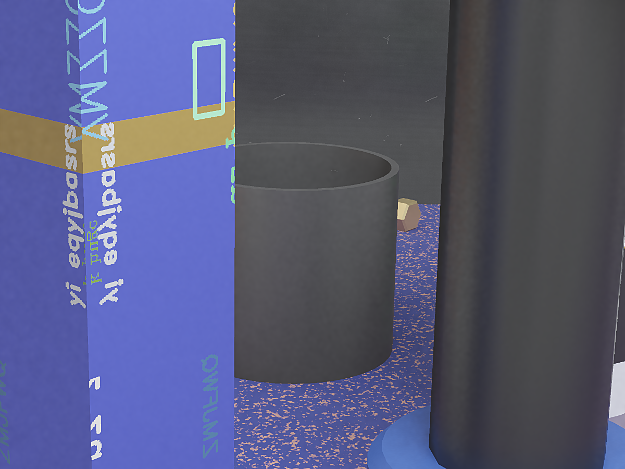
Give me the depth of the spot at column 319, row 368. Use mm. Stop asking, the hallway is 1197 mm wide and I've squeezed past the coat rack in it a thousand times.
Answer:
Approx. 500 mm.
